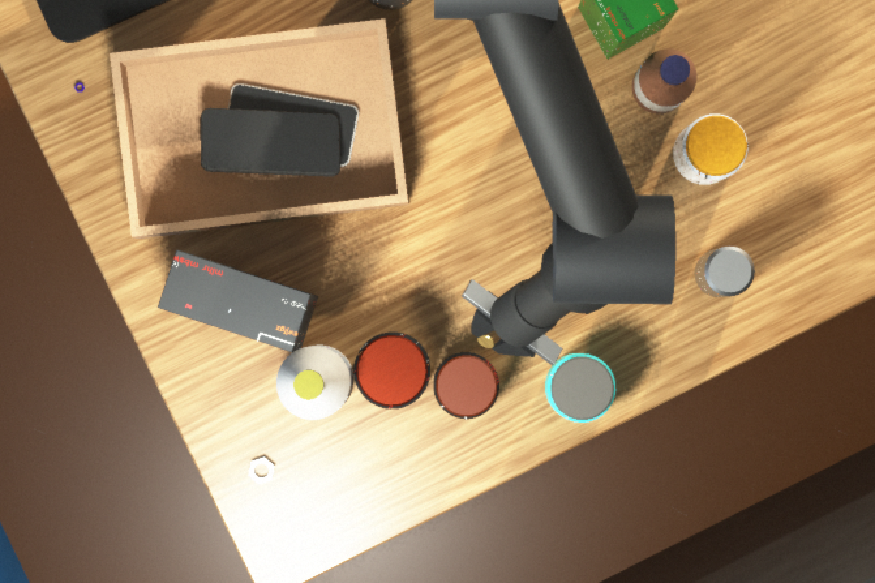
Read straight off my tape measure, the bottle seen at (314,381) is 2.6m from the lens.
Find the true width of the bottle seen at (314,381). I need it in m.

approximately 0.07m

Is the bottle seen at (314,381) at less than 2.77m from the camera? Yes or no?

yes

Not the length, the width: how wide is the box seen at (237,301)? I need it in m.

approximately 0.05m

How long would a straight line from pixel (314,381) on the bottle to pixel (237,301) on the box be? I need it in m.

approximately 0.12m

